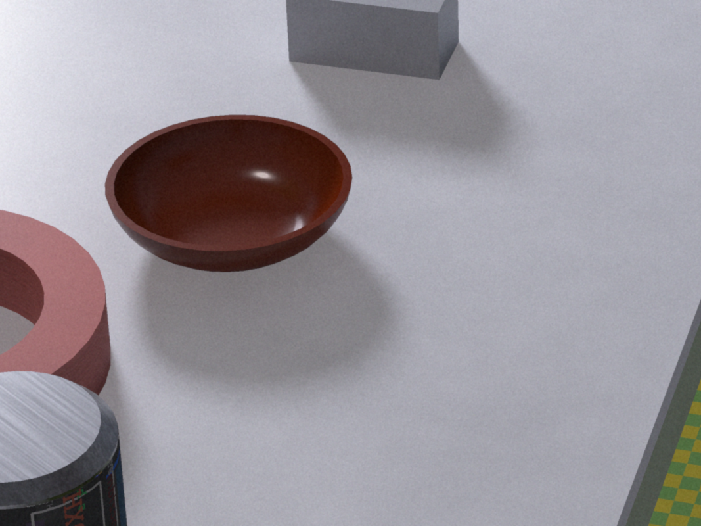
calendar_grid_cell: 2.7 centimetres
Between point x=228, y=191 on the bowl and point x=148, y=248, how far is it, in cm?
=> 5.7 centimetres
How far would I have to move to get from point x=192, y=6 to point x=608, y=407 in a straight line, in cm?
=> 29.1 centimetres
